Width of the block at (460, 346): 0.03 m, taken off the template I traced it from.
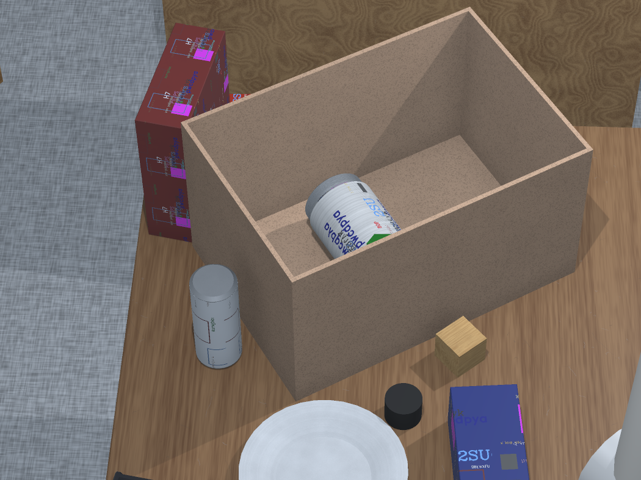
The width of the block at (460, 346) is 0.03 m.
